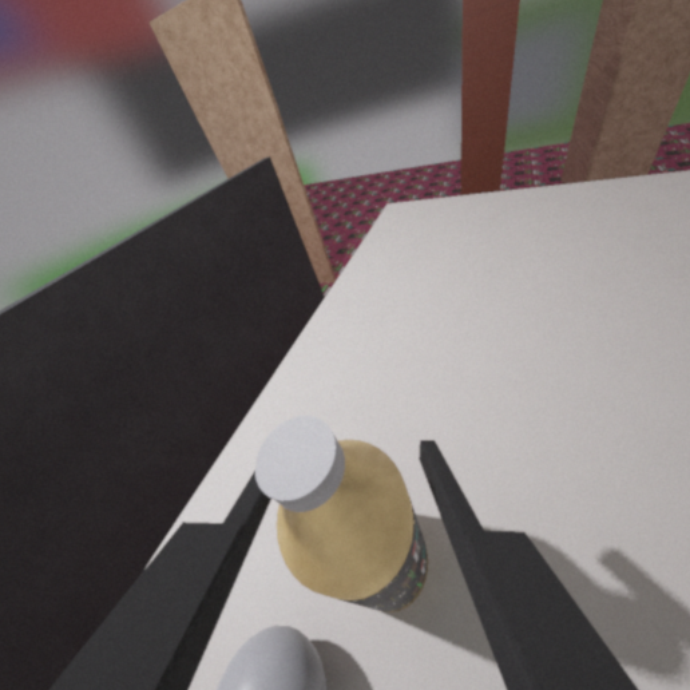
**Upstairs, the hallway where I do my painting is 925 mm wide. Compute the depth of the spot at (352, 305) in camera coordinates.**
486 mm

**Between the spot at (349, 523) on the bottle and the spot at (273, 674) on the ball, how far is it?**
133 mm

